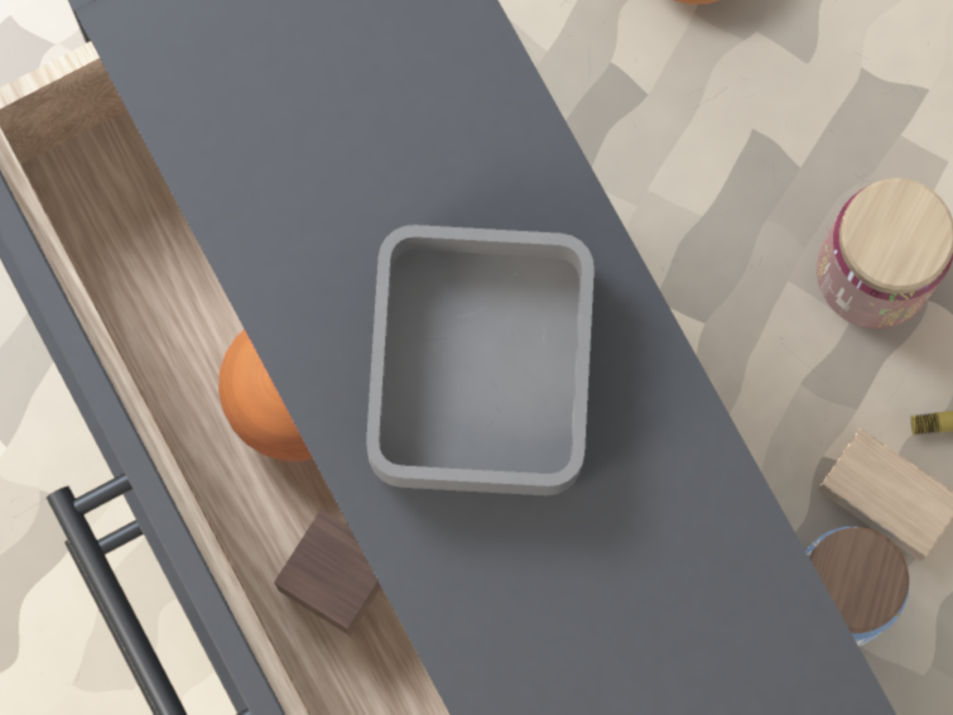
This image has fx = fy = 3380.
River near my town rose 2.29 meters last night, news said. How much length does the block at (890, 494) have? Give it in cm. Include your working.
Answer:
Depth ≈ 188.1 cm
Opposite edges: (838, 458), (943, 531)
Apparent size = √((943 - 838)² + (531 - 458)²) = 128 px
True size = depth · apparent size / focal length = 188.1 · 128 / 3380 = 7.1 cm
